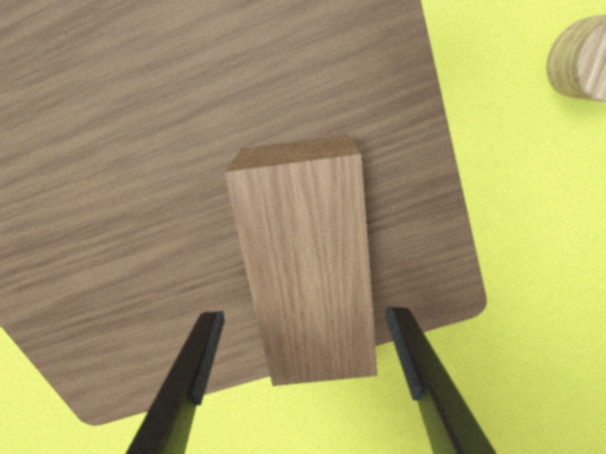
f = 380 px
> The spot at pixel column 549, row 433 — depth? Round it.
Estimated at 10 in.
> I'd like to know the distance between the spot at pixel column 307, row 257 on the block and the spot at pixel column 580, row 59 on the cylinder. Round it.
Close to 5 in.
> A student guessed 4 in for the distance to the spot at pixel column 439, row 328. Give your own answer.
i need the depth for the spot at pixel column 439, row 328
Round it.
9 in, roughly.
